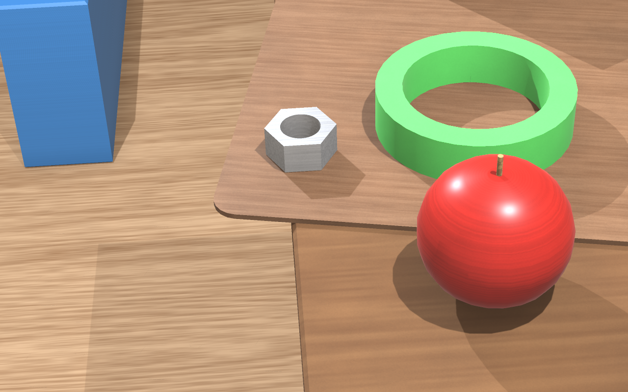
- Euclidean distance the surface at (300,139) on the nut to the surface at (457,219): 13.1 cm.
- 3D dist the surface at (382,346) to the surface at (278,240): 132.7 cm.
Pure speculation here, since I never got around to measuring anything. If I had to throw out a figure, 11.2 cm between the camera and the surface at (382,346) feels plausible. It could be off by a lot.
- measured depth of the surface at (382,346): 58.8 cm.
